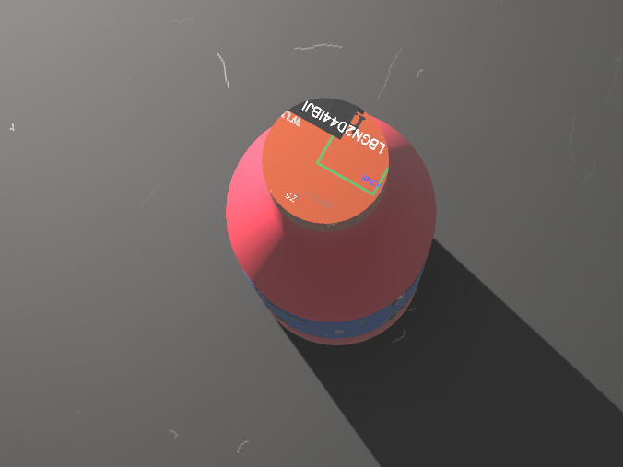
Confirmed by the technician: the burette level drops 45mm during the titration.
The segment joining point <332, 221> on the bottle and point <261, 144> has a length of 92mm.
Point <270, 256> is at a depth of 512mm.
